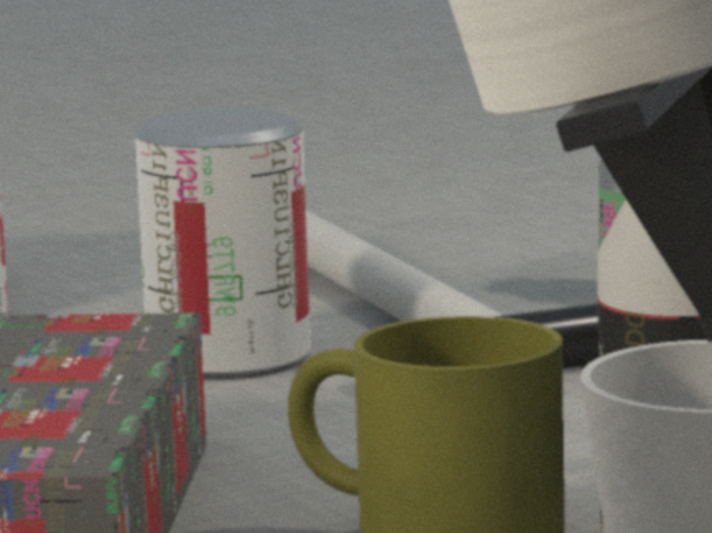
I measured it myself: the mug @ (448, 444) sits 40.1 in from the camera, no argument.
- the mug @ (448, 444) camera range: 40.1 in
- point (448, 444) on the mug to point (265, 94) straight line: 40.2 in
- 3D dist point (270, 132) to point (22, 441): 12 in
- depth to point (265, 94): 79.5 in
